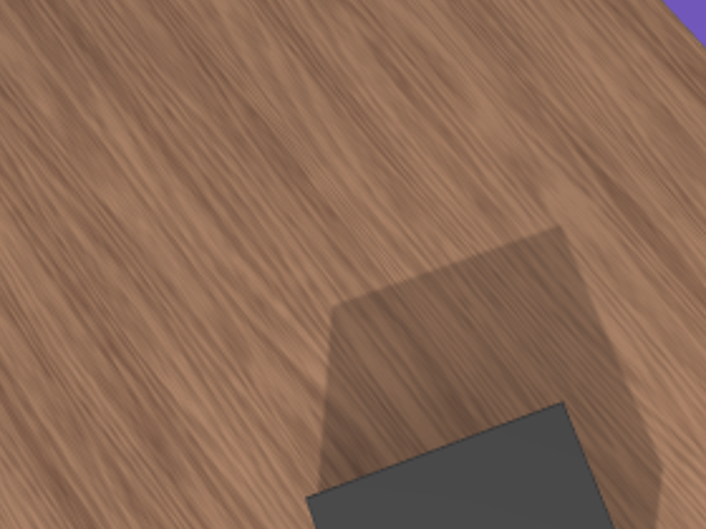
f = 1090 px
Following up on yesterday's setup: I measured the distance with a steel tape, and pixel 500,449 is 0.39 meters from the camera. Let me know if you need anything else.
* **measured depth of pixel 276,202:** 0.481 meters
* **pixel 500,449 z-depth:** 0.39 meters
